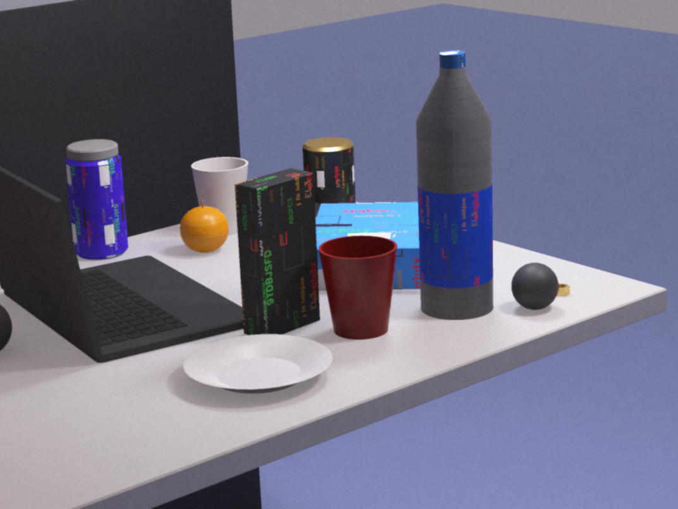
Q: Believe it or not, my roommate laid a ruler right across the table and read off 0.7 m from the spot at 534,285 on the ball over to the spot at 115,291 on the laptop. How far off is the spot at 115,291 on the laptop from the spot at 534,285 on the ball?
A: 0.7 m.
